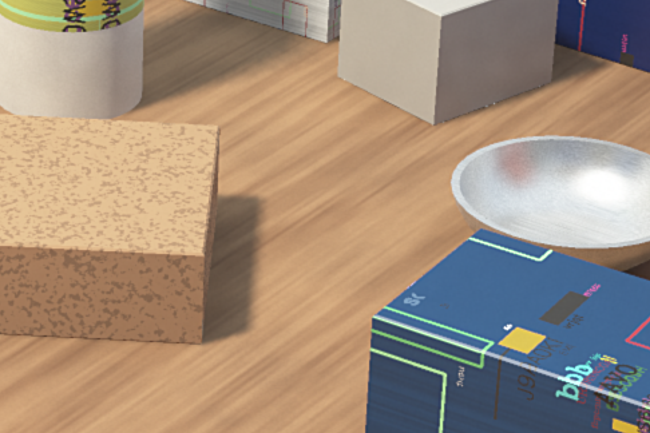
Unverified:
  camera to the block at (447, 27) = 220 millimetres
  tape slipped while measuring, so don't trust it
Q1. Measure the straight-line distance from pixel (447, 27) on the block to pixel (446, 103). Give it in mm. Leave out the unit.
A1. 34

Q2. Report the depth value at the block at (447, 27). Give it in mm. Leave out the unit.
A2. 1181

